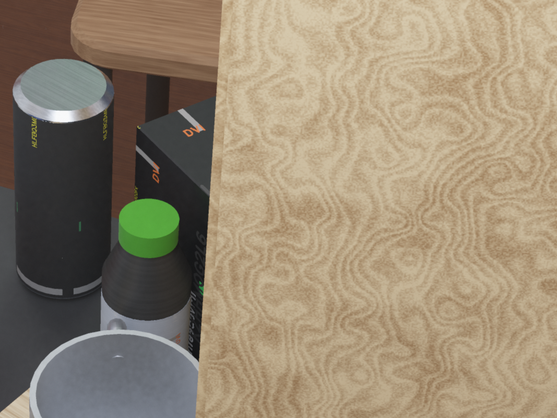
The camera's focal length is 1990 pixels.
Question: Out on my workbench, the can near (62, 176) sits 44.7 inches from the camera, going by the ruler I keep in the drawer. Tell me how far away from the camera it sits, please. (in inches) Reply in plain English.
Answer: The camera is 44.7 inches from the can near (62, 176).

